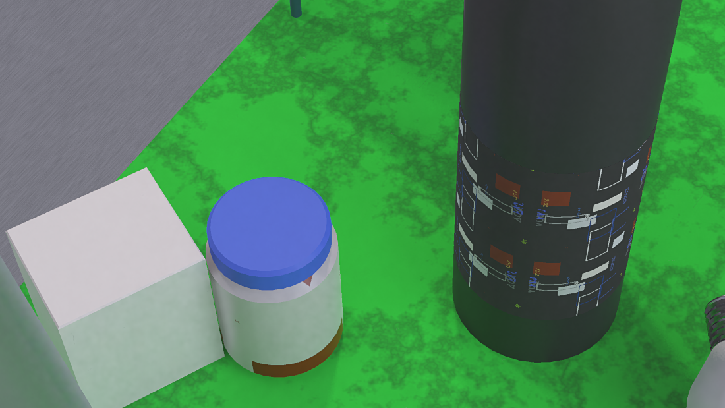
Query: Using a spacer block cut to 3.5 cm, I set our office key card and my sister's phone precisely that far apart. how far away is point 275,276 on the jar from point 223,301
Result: 4.3 cm
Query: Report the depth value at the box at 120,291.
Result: 65.3 cm
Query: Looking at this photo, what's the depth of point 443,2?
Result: 88.5 cm
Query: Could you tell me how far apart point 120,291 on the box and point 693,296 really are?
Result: 30.1 cm
